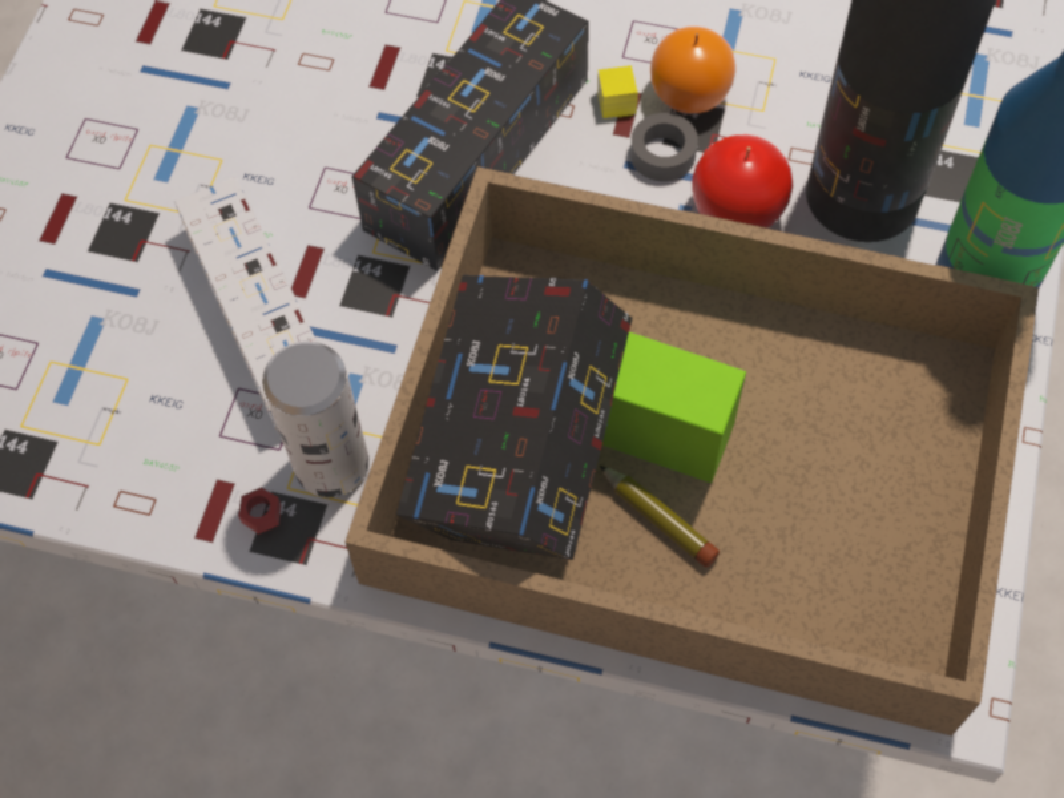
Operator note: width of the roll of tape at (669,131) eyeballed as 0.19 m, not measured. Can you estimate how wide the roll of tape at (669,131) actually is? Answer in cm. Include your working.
Depth ≈ 116.0 cm
Edge pixels: (631, 146), (696, 146)
Apparent span = 696 - 631 = 65 px
Focal length ≈ 1510 px
Physical span = depth × apparent span / focal length = 116.0 × 65 / 1510 = 5.0 cm
